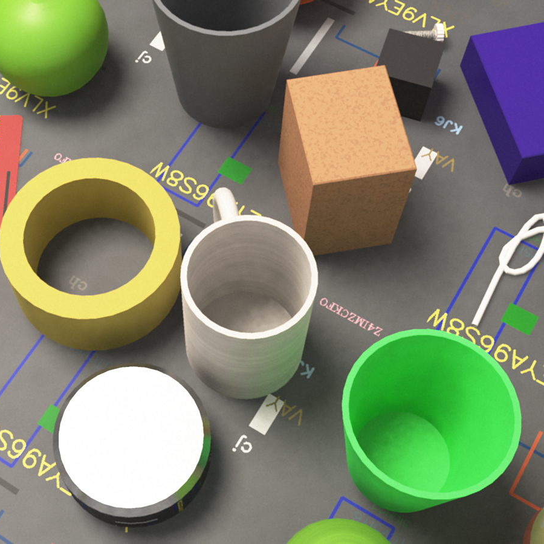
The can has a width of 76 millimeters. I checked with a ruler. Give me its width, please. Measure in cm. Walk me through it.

Real size = 7.6 cm, as given
There's nothing to calculate: the width is 7.6 cm.
